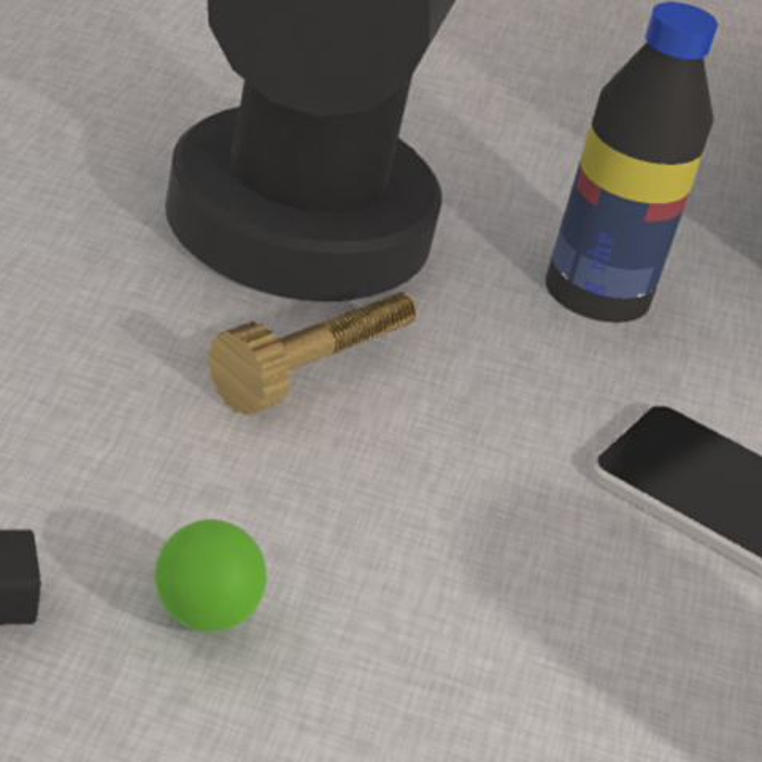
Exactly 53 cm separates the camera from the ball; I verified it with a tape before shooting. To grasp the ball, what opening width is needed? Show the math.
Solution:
Depth = 53.0 cm (from the question)
Endpoints: (154, 575), (265, 575)
Size in the image = 265 - 154 = 111 px
Focal length: about 1950 px
Physical size = depth * size in the image / focal length = 53.0 * 111 / 1950 = 3.0 cm
